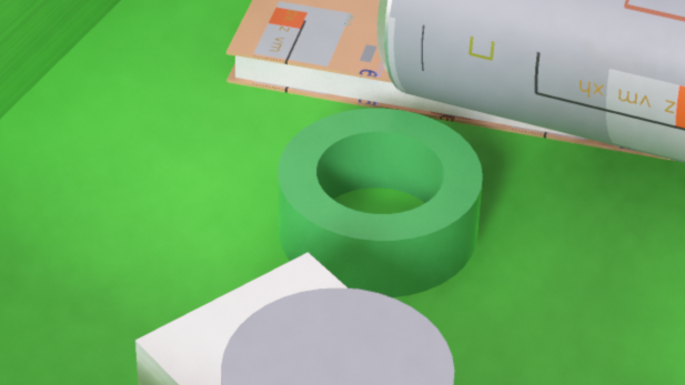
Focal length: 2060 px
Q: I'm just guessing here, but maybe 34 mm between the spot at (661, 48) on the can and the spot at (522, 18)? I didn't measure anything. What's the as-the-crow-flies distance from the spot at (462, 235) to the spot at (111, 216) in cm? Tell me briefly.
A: I get 9.1 centimetres.
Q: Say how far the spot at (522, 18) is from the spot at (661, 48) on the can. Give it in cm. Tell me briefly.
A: approx 3.6 centimetres
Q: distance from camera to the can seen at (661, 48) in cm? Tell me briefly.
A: It's roughly 49.1 centimetres from the lens.
